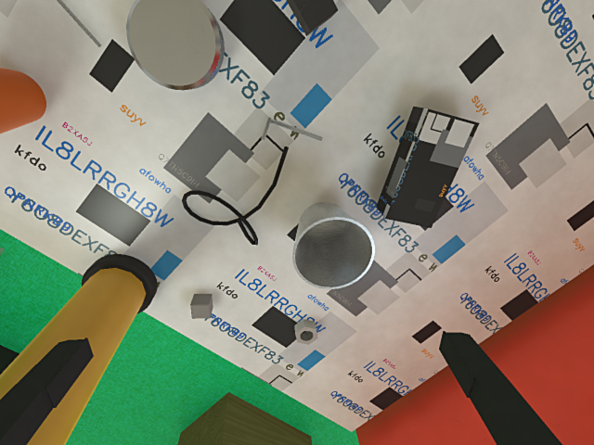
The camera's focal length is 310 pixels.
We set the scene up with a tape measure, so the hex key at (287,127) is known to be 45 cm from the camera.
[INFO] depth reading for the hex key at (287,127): 45 cm
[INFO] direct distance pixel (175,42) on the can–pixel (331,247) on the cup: 36 cm
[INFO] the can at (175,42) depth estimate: 36.3 cm
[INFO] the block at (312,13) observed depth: 36 cm
